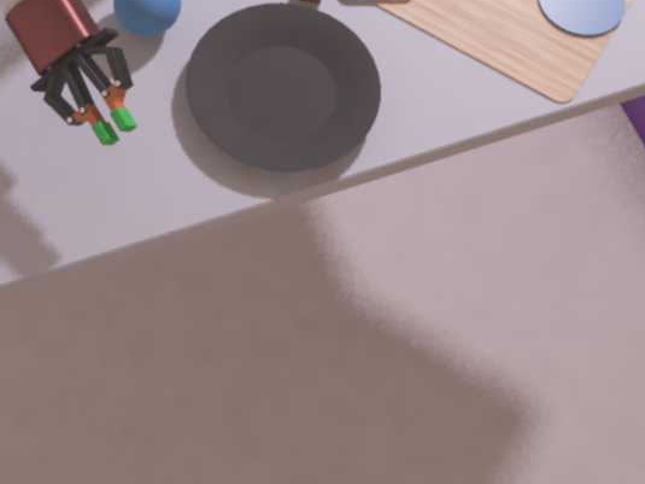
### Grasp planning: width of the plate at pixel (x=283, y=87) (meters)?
0.18 meters.

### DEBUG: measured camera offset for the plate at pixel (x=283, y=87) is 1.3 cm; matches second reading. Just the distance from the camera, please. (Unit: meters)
I think there's been a mix-up: it looks like 1.28 meters, not 1.3 cm.

